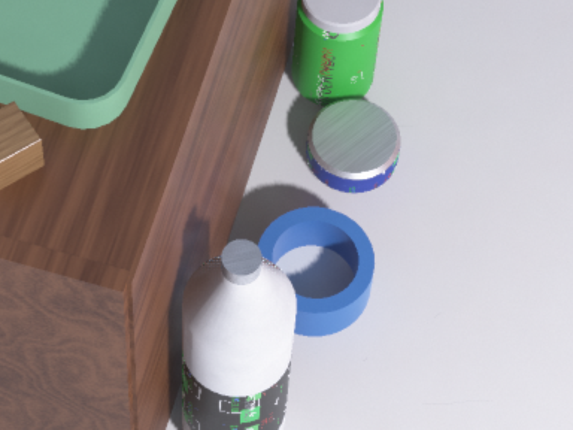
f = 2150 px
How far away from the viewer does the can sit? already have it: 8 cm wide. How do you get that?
Actual size ≈ 8.0 cm, as given
Edge pixels: (308, 141), (399, 151)
Apparent size = sqrt((399 - 308)^2 + (151 - 141)^2) = 92 px
Distance = focal length * actual size / apparent size = 2150 * 8.0 / 92 = 187.0 cm
